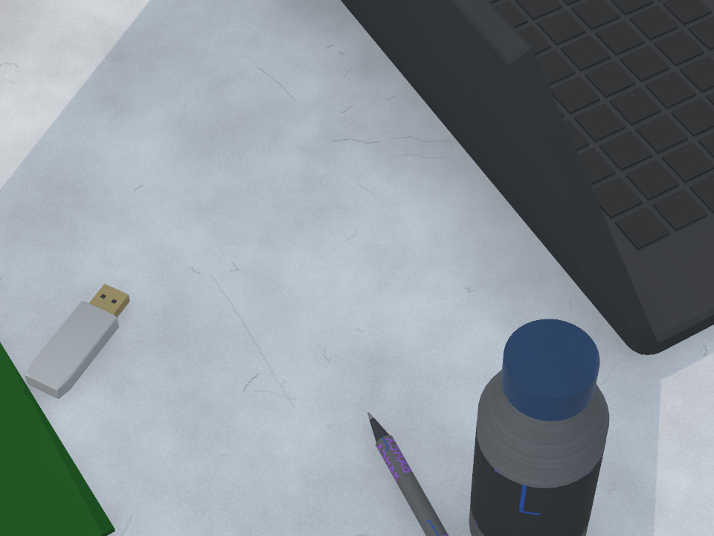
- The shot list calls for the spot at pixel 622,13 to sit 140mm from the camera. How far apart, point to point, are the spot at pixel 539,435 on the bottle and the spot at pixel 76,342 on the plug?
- 209mm
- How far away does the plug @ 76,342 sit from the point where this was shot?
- 610mm
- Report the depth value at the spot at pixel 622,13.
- 712mm
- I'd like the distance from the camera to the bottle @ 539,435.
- 488mm
